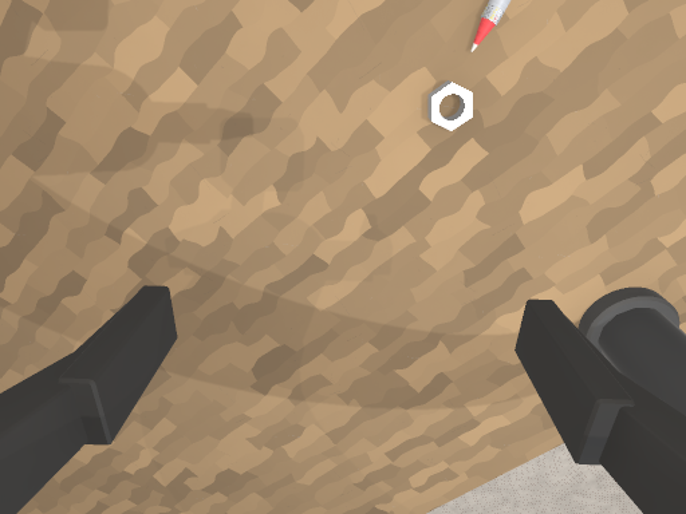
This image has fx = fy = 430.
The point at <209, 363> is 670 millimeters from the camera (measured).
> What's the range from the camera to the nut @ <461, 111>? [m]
The range from the camera to the nut @ <461, 111> is 0.476m.
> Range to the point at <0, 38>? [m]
The point at <0, 38> has a depth from the camera of 0.466m.
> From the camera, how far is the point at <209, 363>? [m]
Measured from the camera, the point at <209, 363> is 0.67m away.
